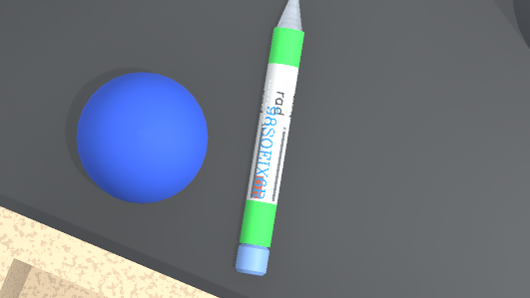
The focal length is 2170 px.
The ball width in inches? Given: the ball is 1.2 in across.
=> 1.2 in
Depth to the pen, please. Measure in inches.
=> 20.5 in
